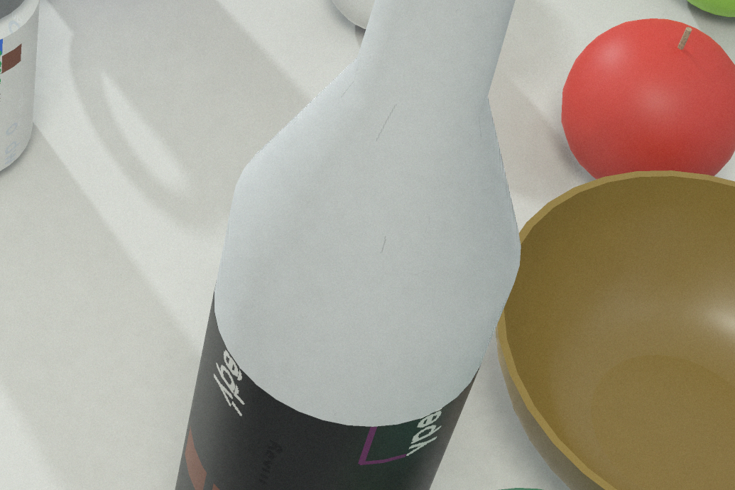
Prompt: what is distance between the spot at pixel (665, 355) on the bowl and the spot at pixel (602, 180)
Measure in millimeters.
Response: 76 millimeters.

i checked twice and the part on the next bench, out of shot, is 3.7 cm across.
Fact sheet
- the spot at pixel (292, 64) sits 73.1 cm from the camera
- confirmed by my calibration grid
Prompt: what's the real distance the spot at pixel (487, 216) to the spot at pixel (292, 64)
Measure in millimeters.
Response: 345 millimeters.

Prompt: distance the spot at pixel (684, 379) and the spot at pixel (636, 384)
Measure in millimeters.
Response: 21 millimeters.

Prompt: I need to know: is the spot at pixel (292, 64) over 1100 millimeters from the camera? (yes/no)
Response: No.

